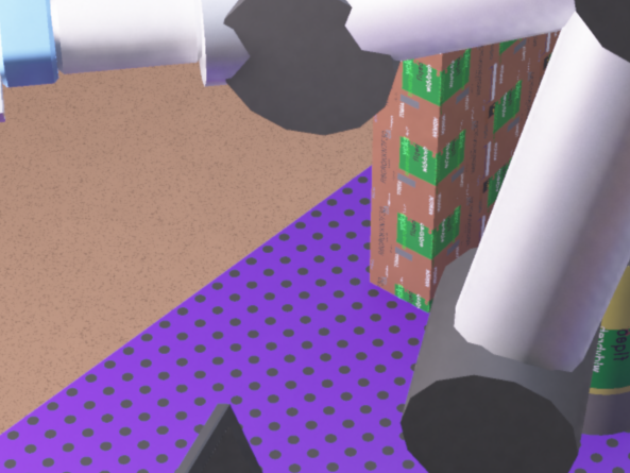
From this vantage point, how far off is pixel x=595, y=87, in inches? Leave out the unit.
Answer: 34.3
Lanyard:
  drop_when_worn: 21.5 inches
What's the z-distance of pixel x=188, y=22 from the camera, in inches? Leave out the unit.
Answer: 39.5
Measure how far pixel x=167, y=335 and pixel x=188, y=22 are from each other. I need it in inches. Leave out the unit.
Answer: 15.5
